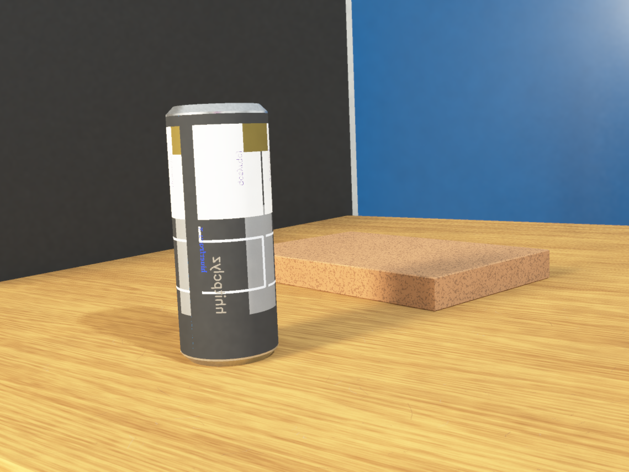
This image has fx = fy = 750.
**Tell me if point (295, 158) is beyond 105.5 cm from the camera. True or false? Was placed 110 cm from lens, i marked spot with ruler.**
True.

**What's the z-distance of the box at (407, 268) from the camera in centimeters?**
57.7

